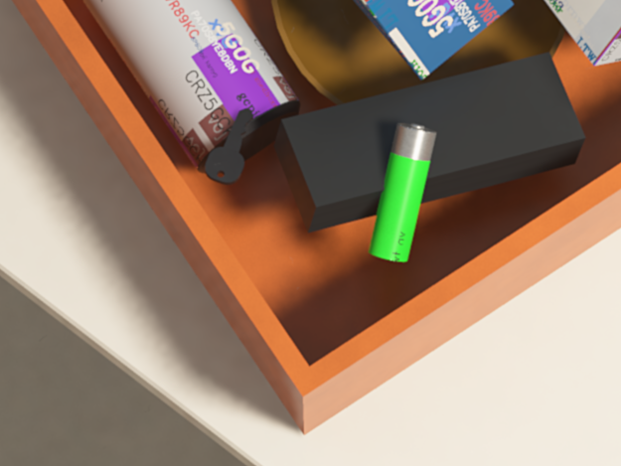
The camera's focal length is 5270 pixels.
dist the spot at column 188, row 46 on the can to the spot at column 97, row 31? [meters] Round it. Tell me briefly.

I get 0.1 m.

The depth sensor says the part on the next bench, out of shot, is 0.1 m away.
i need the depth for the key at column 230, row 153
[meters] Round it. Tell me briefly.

I'd say 2.8 m.

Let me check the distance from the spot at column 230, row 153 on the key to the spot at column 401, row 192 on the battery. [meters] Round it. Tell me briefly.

The distance is about 0.1 m.

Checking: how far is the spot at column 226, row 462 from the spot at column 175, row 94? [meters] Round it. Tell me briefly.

About 0.8 m, straight-line.

